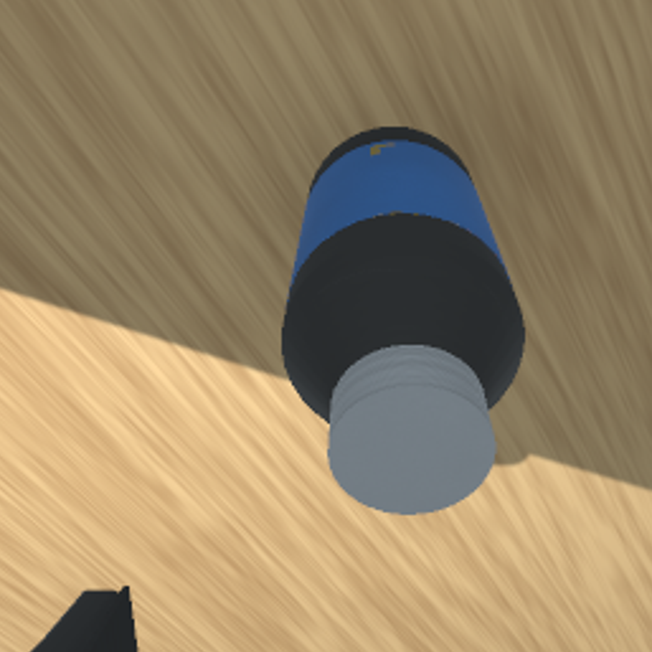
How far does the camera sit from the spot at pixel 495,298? I'd say 14.1 cm.
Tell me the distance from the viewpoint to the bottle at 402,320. 13.1 cm, roughly.
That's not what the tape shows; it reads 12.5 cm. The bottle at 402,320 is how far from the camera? The camera is 12.5 cm from the bottle at 402,320.
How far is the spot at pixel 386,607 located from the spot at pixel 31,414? Straight line: 16.9 cm.
